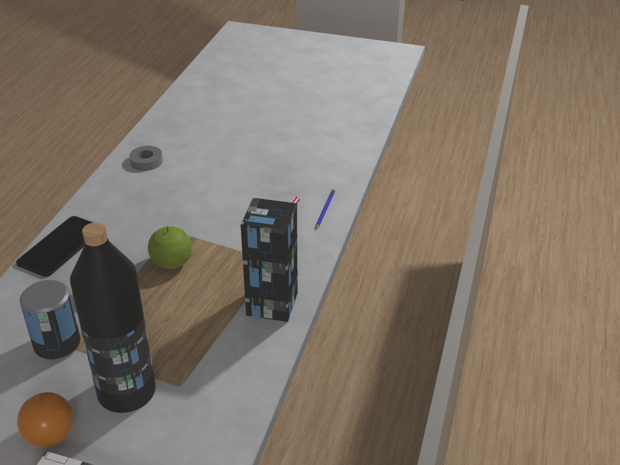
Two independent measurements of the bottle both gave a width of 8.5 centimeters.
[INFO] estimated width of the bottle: 8.5 centimeters.
